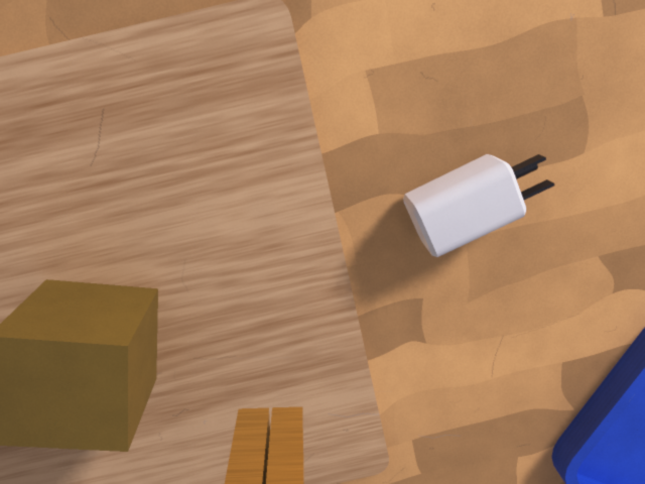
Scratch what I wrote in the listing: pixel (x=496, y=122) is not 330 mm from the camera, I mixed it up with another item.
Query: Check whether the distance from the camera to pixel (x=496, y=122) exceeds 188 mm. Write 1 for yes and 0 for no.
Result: 1
